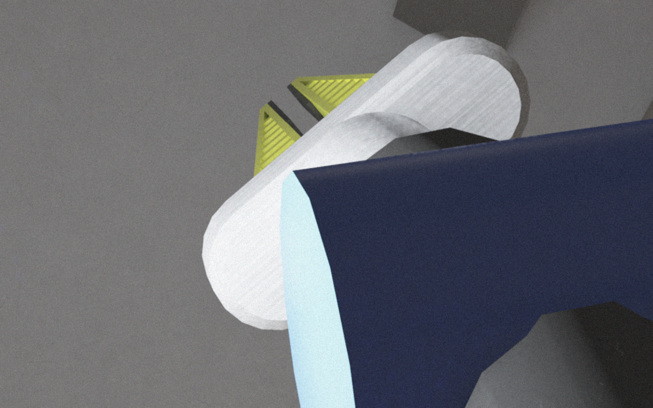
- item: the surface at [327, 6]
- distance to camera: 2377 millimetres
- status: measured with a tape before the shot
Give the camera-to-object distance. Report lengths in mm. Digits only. 2377
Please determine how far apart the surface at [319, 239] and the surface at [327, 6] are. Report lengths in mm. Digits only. 2067
